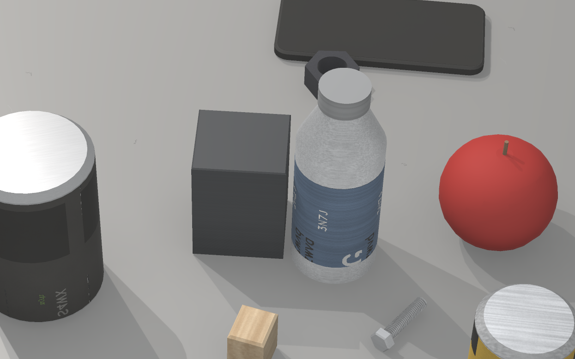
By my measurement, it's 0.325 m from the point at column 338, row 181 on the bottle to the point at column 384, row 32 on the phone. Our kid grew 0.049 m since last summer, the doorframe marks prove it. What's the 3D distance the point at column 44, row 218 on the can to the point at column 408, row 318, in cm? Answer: Straight line: 30.1 centimeters.
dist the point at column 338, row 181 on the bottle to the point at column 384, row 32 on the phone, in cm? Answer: It comes to 32.5 centimeters.
